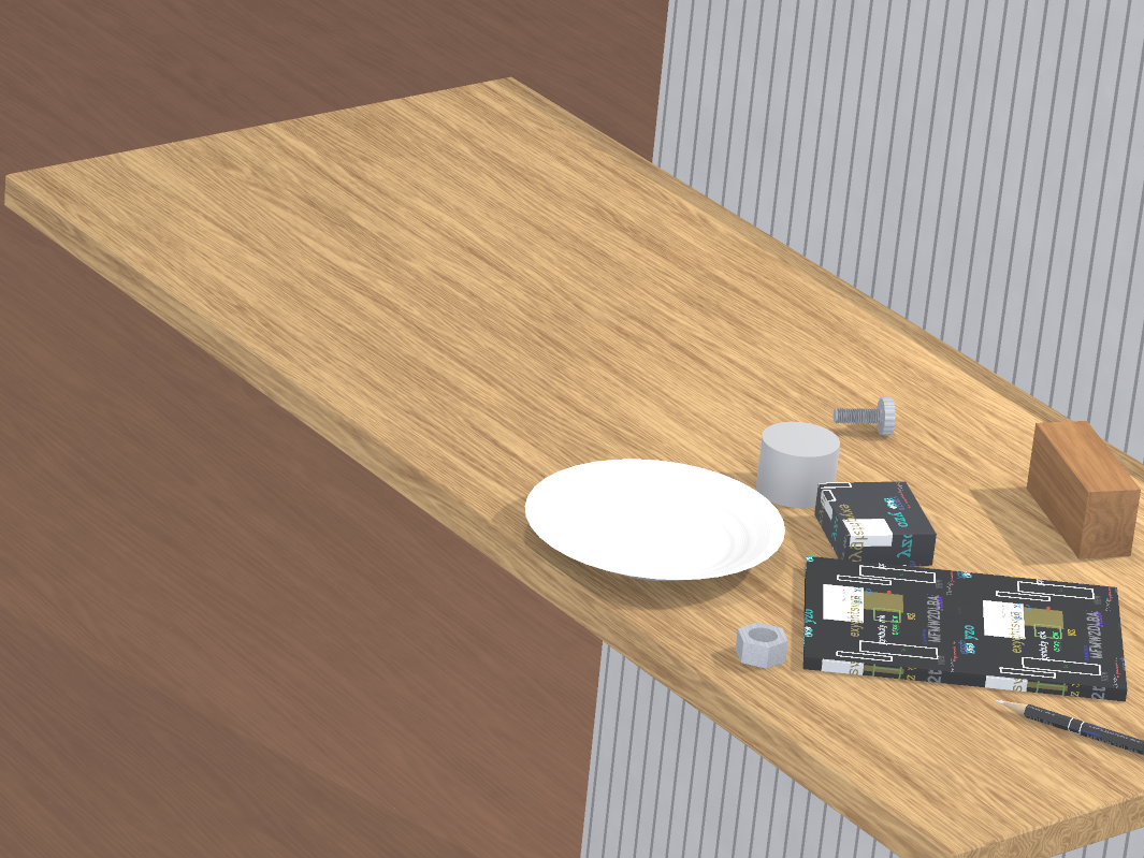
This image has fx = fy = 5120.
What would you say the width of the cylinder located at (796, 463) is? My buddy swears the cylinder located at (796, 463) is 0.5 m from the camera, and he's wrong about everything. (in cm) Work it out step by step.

Depth ≈ 378.4 cm
Edges: (759, 460), (836, 469)
Size in pixels = √((836 − 759)² + (469 − 460)²) = 78 px
Actual size = depth × size in pixels ÷ focal length = 378.4 × 78 ÷ 5120 = 5.8 cm
